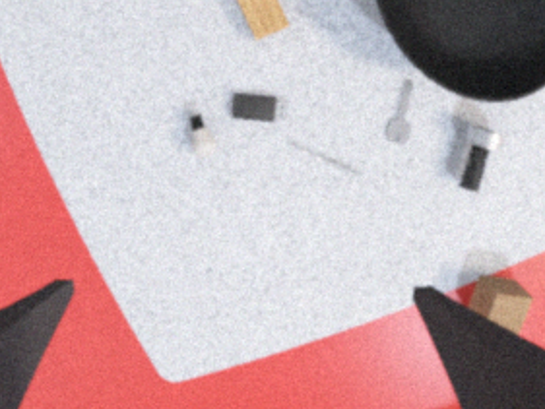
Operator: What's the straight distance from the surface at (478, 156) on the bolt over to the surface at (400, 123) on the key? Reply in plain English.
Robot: The 3D distance between the surface at (478, 156) on the bolt and the surface at (400, 123) on the key comes to 6.8cm.
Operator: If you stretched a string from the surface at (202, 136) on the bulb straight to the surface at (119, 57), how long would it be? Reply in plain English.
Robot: The surface at (202, 136) on the bulb and the surface at (119, 57) are 9.6cm apart.
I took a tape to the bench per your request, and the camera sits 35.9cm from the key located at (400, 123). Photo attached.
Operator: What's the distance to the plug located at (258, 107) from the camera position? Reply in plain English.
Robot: The camera is separated from the plug located at (258, 107) by 35.2cm.
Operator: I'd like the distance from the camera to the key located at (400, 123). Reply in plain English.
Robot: The camera sees the key located at (400, 123) at a depth of 35.9cm.
